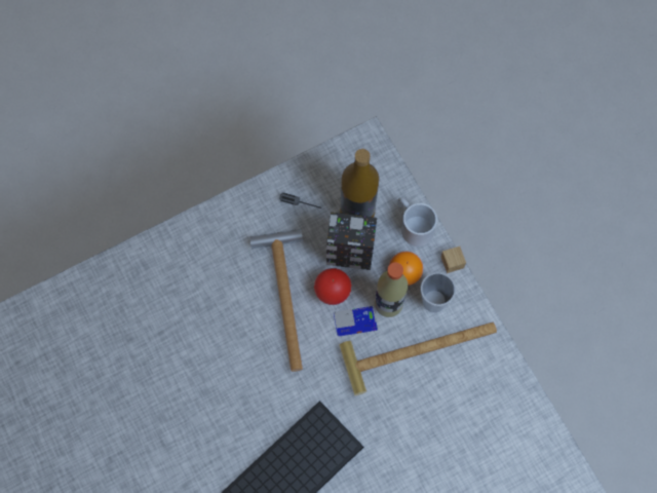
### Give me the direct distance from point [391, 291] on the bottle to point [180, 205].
Approximately 1.19 metres.

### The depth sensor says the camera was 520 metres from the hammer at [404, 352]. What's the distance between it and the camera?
I think there's been a mix-up: it looks like 2.42 metres, not 520 metres.

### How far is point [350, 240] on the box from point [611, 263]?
Approximately 1.2 metres.

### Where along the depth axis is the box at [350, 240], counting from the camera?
Approximately 2.37 metres.

